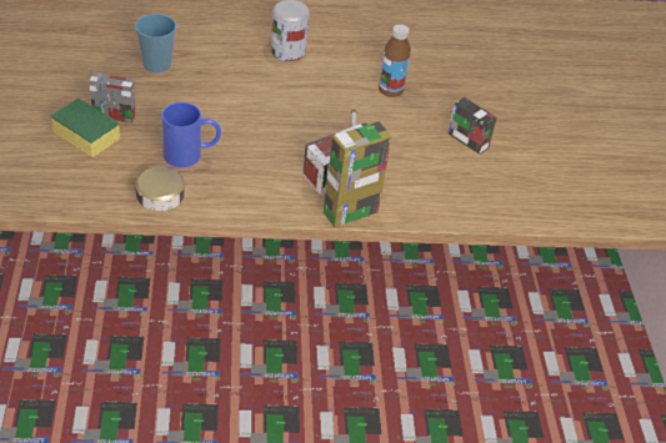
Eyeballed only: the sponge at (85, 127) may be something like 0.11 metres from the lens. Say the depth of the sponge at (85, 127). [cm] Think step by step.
True span ≈ 11.9 cm
Opposite edges: (59, 110), (112, 144)
Span in pixels = √((112 - 59)² + (144 - 110)²) = 63 px
Focal length ≈ 1000 px
Depth = focal length · true span / span in pixels = 1000 · 11.9 / 63 = 188.9 cm
